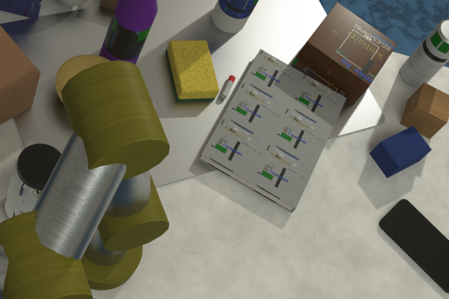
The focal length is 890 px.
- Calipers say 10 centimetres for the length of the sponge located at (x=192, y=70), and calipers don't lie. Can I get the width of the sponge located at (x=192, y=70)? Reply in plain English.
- 7 centimetres
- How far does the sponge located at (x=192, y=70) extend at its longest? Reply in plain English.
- 10 centimetres.
